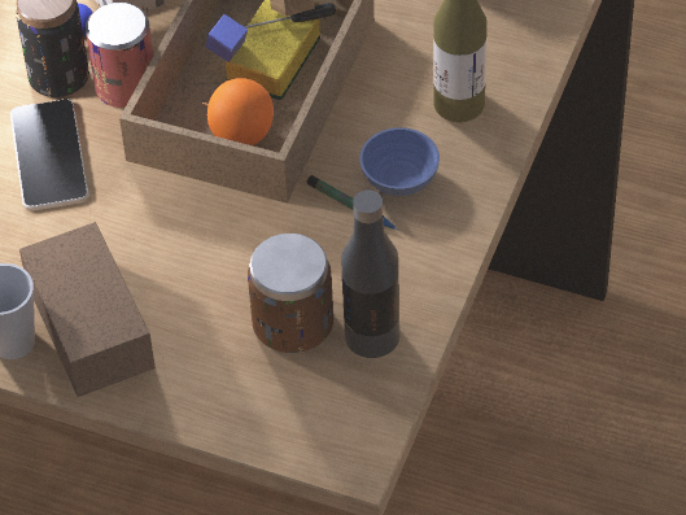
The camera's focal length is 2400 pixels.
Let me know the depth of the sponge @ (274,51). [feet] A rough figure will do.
9 ft.
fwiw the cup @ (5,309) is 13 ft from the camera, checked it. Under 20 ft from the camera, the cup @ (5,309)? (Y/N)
Y.
